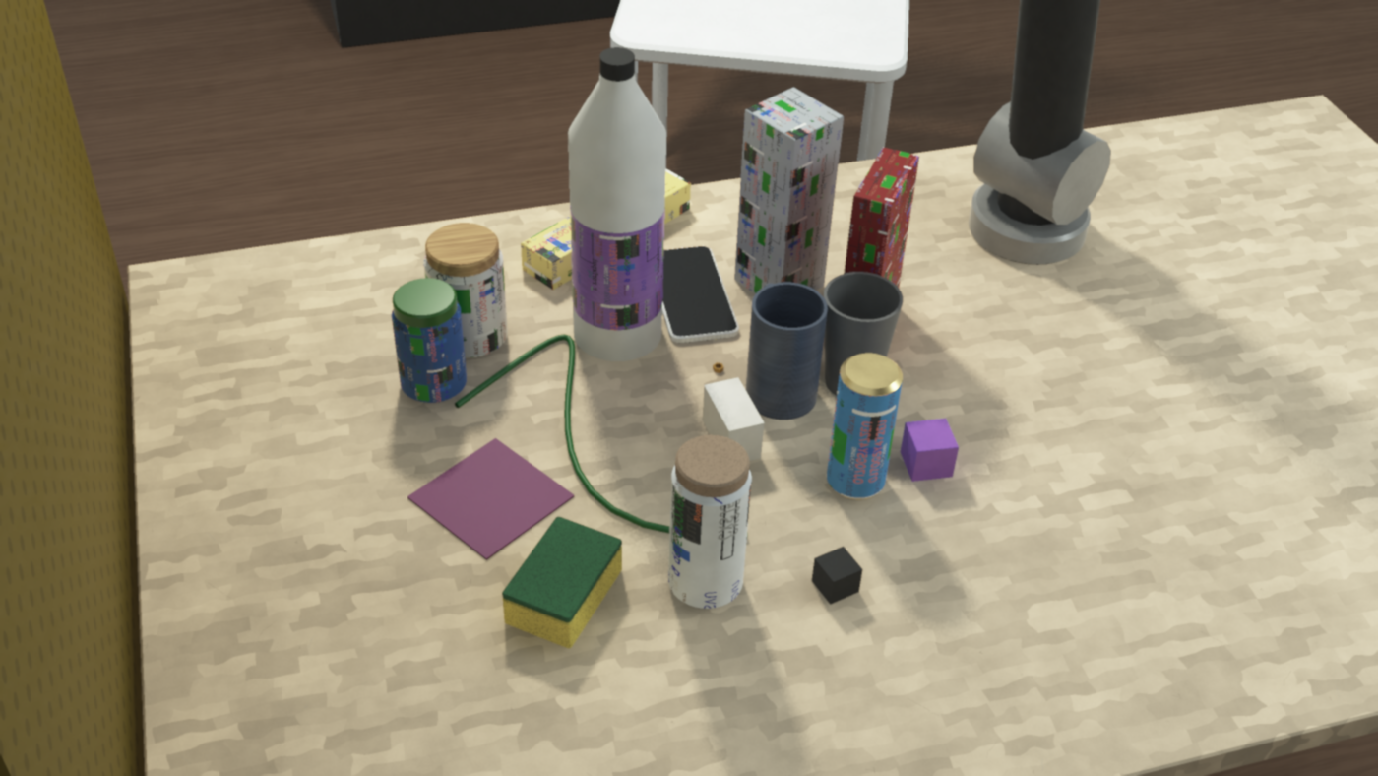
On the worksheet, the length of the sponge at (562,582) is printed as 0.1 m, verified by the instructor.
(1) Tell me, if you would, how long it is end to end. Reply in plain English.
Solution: Using the given value, 0.1 m.
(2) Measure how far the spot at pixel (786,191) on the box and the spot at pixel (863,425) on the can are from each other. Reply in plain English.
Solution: Straight line: 0.27 m.
